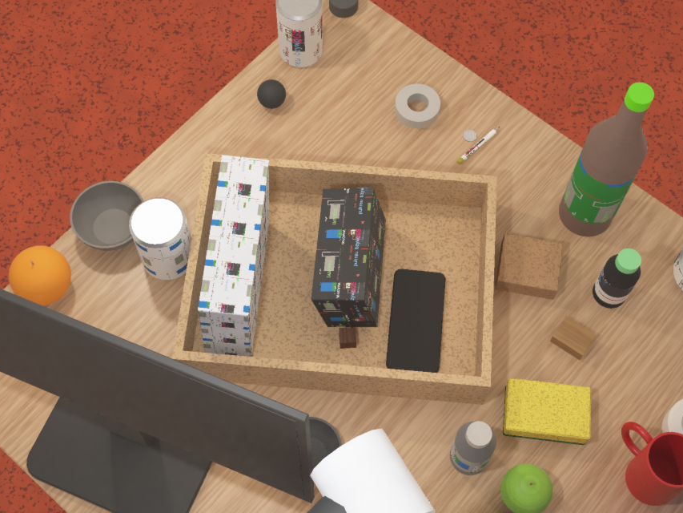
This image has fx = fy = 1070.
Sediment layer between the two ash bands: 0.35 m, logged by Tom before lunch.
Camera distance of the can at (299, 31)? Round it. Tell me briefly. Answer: The depth is 1.5 m.
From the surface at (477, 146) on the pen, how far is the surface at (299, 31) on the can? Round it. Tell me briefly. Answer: About 0.3 m apart.
